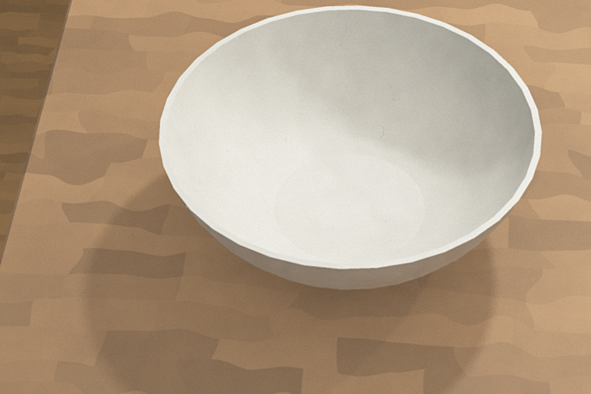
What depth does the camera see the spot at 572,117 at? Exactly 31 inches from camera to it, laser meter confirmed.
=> It's 31 inches away.
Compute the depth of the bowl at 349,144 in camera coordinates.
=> It's 30.3 inches away.
